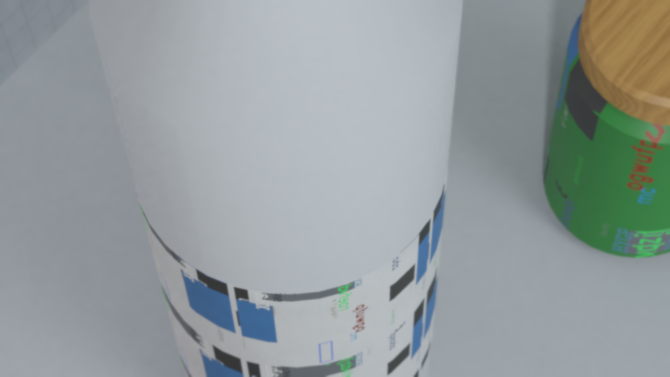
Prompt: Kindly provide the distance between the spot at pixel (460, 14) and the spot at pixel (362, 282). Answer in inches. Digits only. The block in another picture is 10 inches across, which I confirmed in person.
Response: 3.5

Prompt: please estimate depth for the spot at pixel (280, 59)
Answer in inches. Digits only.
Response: 13.4

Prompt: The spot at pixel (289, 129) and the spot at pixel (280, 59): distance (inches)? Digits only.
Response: 0.7

